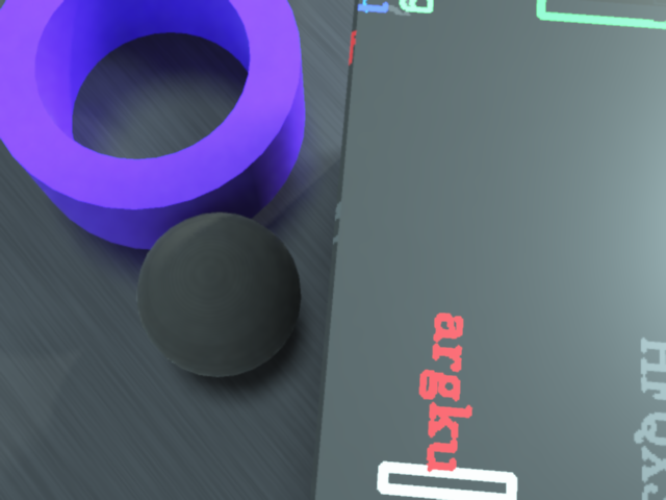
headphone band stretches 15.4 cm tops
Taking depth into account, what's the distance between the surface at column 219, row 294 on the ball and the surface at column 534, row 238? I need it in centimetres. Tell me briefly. Approximately 16.3 cm.
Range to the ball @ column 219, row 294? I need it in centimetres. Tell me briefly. Close to 30 cm.
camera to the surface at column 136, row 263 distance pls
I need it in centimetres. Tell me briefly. Estimated at 36.1 cm.
